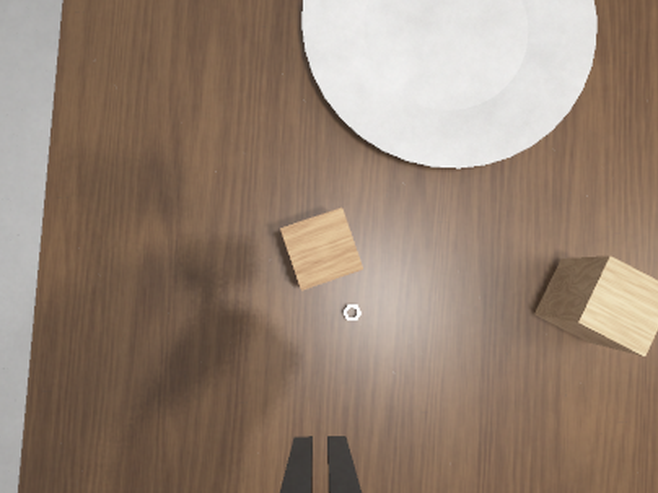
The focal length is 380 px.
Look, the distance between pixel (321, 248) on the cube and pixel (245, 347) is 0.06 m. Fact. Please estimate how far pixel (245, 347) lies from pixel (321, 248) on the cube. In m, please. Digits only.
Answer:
0.06
